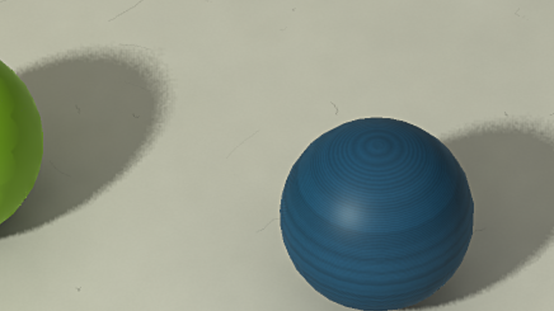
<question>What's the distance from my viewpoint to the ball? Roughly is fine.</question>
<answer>approximately 54 centimetres</answer>
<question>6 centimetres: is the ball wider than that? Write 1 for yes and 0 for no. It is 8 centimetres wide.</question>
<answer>1</answer>
